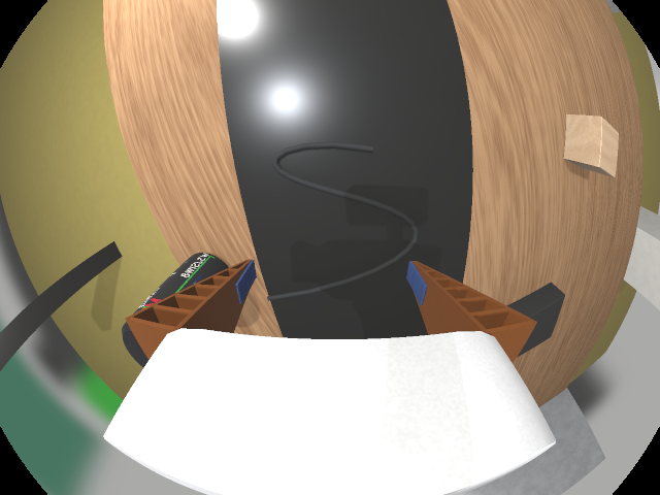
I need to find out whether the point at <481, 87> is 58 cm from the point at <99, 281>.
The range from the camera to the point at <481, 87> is 15 cm.
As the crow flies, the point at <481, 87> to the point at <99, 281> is 221.1 cm.
